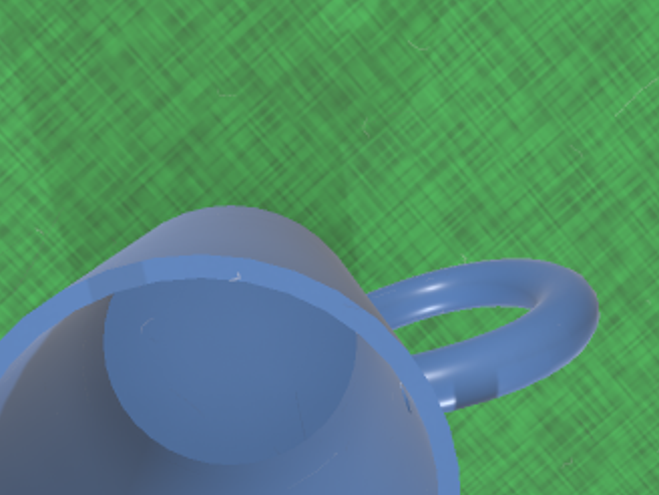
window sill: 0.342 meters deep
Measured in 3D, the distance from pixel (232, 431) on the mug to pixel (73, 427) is 0.048 meters.
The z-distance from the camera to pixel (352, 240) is 0.184 meters.
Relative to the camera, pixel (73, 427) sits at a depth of 0.144 meters.
